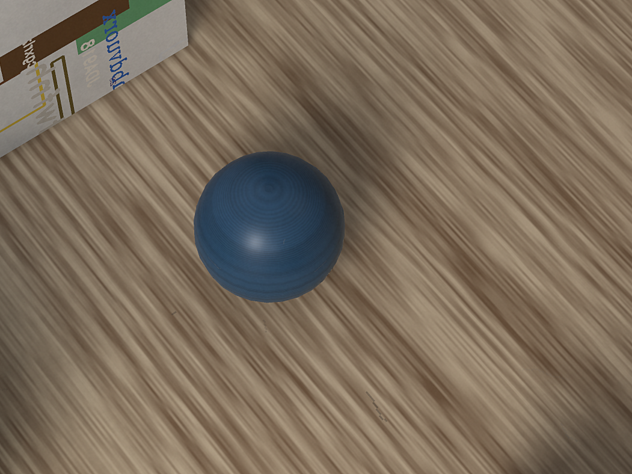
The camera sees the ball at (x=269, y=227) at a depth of 413 millimeters.
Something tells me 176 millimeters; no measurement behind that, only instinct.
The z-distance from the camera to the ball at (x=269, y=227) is 413 millimeters.
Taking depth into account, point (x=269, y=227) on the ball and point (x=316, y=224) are 11 millimeters apart.
